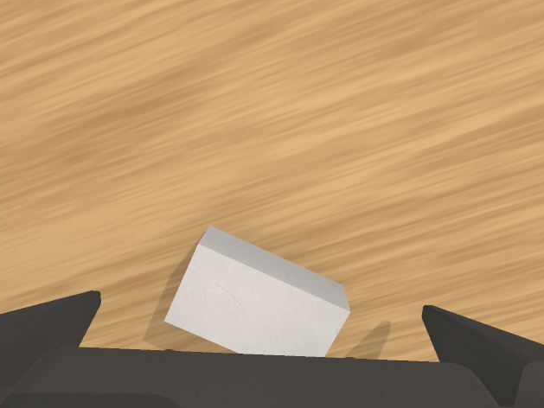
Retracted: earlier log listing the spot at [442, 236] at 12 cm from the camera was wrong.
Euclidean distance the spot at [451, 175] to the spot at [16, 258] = 16.1 cm
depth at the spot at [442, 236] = 13.9 cm
